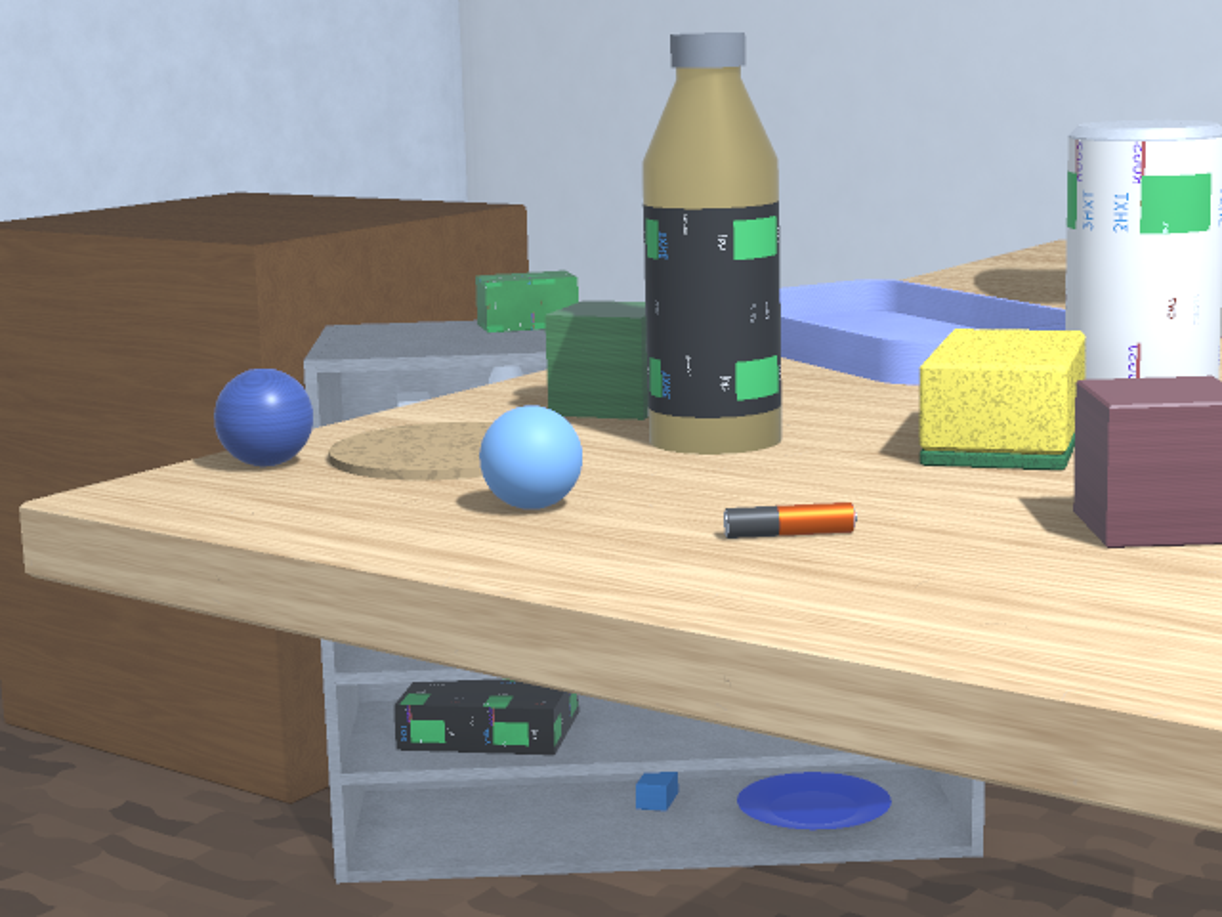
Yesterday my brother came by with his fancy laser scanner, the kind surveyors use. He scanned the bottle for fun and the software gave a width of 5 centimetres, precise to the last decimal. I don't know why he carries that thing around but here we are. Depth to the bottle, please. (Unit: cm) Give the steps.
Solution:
True span ≈ 5.0 cm (given)
Endpoints: (643, 244), (777, 242)
Span in the image = √((777 - 643)² + (244 - 242)²) = 134 px
Focal length ≈ 2110 px
Depth = focal length × true span / span in the image = 2110 × 5.0 / 134 = 78.7 cm
